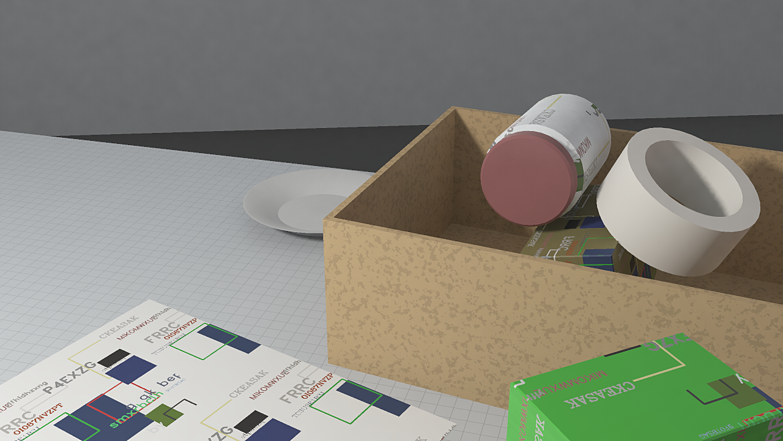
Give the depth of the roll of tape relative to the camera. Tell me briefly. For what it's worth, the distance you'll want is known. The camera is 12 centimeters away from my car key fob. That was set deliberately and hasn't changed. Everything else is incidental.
Close to 61.6 centimeters.
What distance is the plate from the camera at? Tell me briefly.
93.8 centimeters or so.
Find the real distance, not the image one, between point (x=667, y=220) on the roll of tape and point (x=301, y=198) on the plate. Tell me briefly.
The distance is about 42.7 centimeters.
